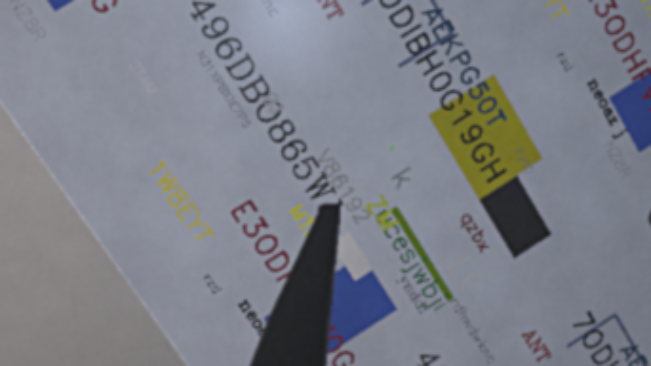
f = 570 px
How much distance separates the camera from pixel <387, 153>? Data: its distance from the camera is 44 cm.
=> 44 cm
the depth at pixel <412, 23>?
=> around 42.3 cm
